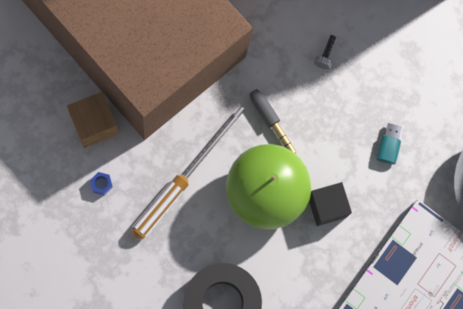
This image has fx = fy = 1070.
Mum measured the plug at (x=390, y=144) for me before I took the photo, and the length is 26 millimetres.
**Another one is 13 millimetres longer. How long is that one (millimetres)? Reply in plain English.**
That comes to 39 millimetres.

